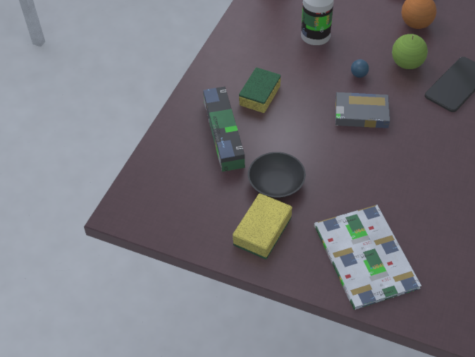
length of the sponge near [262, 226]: 0.11 metres
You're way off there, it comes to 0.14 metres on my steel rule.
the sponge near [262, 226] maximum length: 0.14 metres
